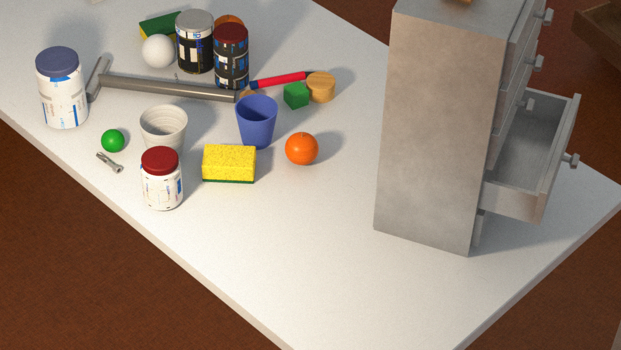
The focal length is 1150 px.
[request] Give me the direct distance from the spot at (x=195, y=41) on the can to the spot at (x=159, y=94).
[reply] 0.4 feet
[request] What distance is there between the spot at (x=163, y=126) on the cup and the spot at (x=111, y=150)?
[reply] 0.3 feet
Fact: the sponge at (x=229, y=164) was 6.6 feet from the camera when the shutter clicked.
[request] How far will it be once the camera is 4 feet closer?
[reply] 2.6 feet
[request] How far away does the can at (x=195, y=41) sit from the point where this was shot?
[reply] 7.2 feet
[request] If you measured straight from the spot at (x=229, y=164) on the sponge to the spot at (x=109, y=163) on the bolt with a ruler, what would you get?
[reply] 0.7 feet
